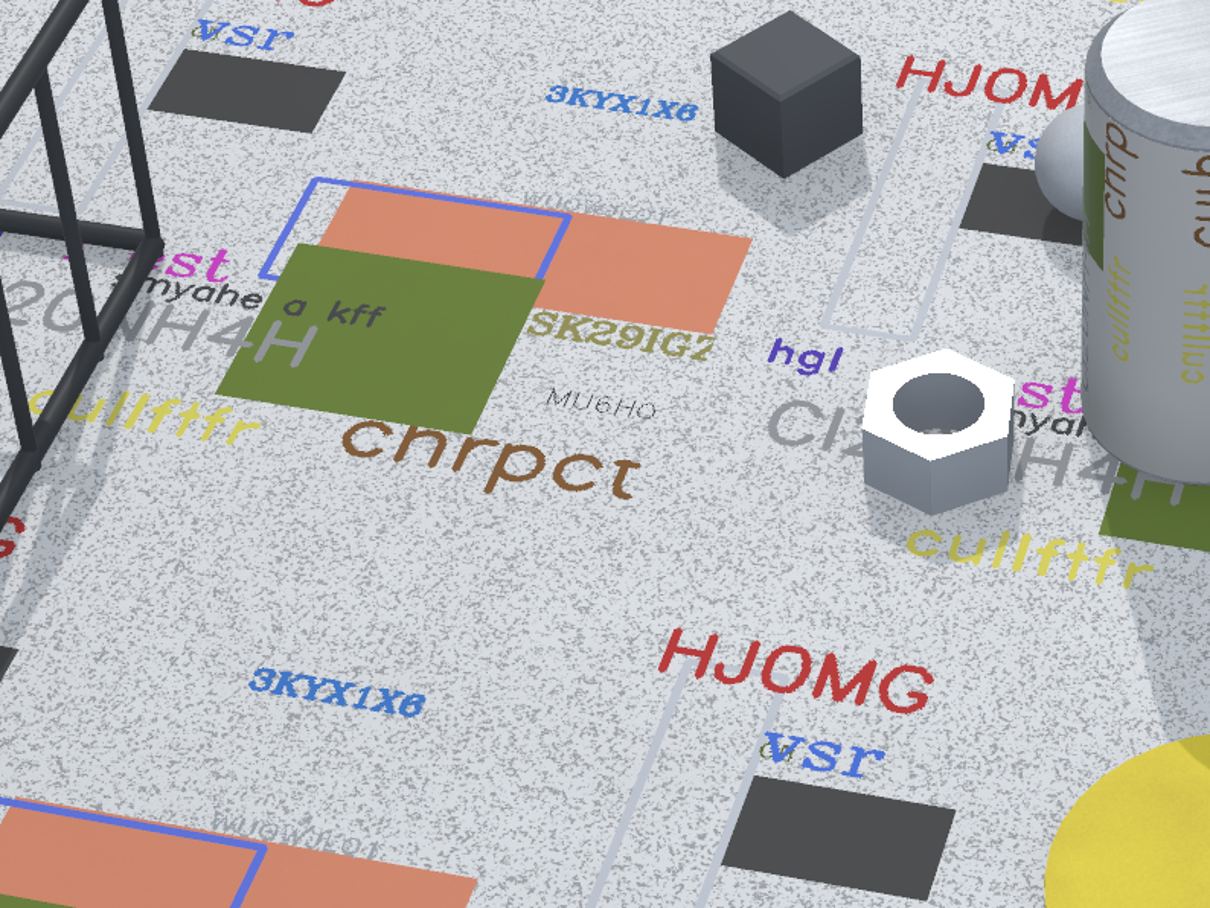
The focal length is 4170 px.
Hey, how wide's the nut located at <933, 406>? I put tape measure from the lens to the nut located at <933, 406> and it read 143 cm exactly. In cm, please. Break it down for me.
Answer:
Depth ~ 143.0 cm (your figure)
Endpoints: (863, 432), (1014, 432)
Apparent span = 1014 - 863 = 151 px
True span = depth * apparent span / focal length = 143.0 * 151 / 4170 = 5.2 cm
